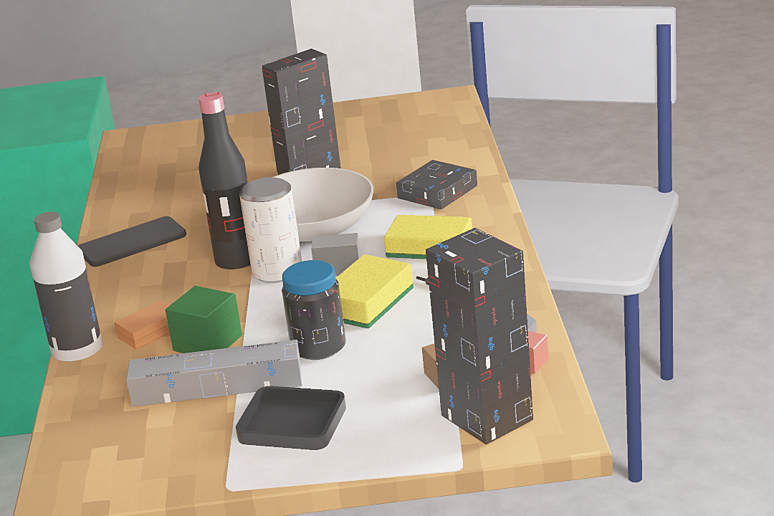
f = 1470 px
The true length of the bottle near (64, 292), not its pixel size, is 19 cm.
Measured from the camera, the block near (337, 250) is 187 cm away.
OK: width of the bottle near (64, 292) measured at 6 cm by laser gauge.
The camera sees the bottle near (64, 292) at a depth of 166 cm.
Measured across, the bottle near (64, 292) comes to 6 cm.
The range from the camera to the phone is 195 cm.
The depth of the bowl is 198 cm.
